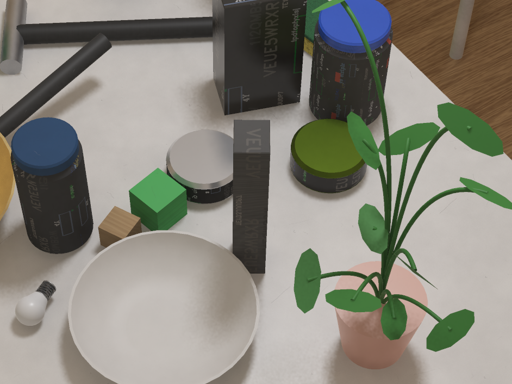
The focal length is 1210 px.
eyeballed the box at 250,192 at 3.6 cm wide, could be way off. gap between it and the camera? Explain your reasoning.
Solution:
Actual span ≈ 3.3 cm
Endpoints: (233, 196), (268, 196)
Span in pixels = 268 - 233 = 35 px
Distance = focal length * actual span / span in pixels = 1210 * 3.3 / 35 = 114.1 cm
